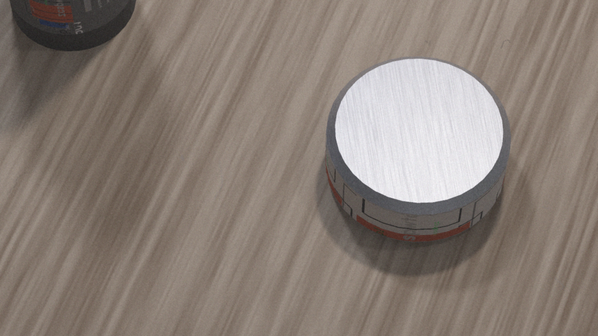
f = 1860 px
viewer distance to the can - 0.84 m
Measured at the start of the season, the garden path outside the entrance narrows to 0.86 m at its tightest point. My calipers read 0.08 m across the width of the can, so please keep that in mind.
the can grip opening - 0.08 m
